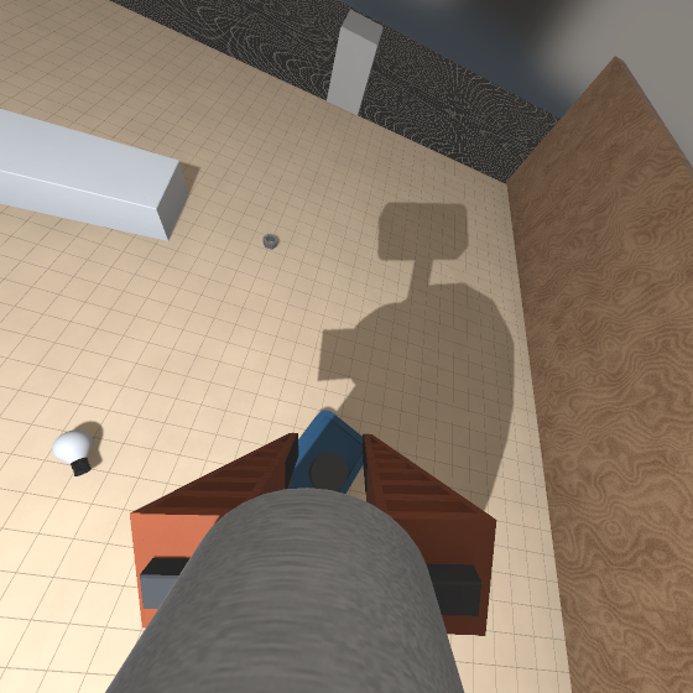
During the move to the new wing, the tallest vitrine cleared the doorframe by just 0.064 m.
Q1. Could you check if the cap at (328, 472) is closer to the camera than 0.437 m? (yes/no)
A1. yes

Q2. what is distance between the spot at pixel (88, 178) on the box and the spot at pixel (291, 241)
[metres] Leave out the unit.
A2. 0.242

